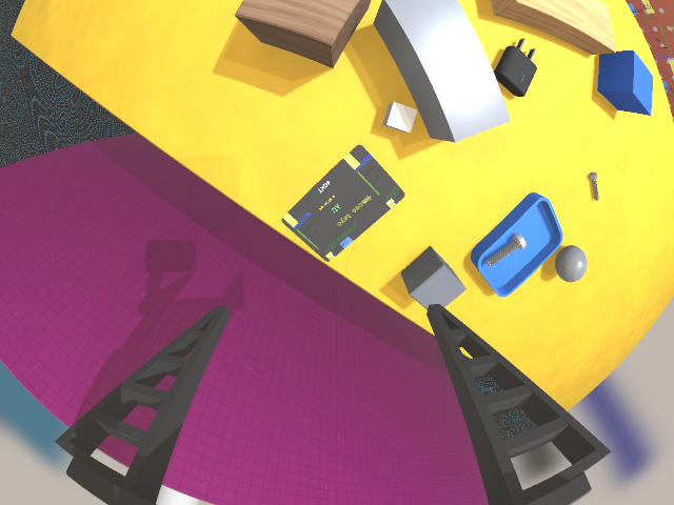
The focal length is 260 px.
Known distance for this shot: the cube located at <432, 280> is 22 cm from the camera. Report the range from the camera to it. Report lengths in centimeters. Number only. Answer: 22
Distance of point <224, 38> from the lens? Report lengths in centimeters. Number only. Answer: 15.9
